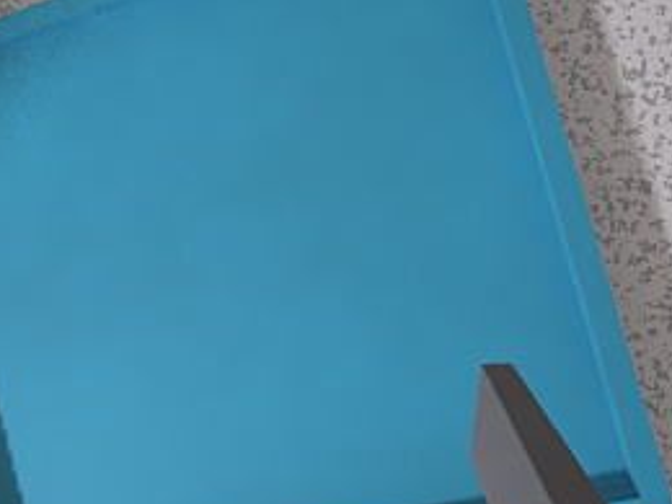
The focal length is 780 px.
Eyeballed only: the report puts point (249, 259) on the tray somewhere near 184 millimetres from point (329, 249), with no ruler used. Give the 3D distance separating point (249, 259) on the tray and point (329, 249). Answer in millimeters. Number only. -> 24
